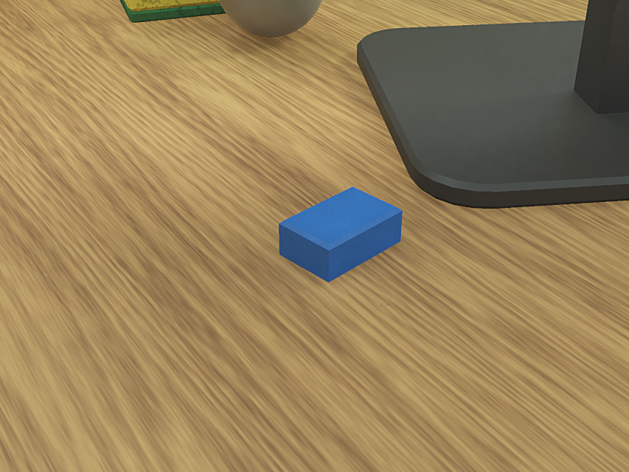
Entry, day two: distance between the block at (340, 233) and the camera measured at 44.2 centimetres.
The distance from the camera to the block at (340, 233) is 44.2 centimetres.
